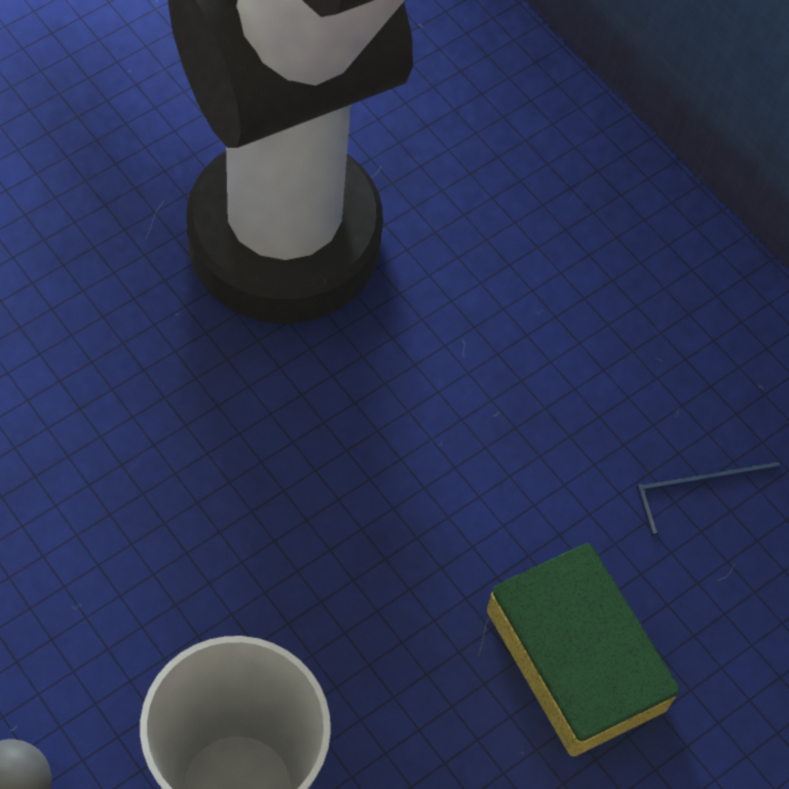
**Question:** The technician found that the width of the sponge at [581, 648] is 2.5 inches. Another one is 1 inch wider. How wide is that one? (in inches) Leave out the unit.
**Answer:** 3.5

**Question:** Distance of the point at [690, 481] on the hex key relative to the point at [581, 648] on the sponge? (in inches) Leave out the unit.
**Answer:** 5.2

